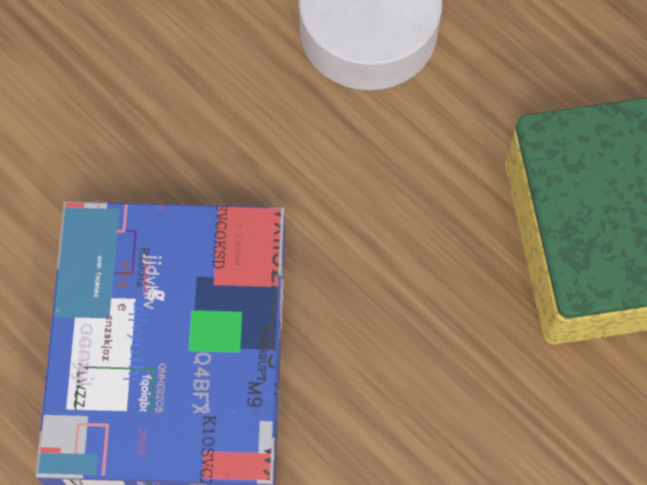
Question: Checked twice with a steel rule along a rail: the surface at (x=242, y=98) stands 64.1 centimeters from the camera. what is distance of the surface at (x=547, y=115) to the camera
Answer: 58.9 centimeters

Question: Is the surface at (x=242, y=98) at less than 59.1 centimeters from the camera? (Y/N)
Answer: N

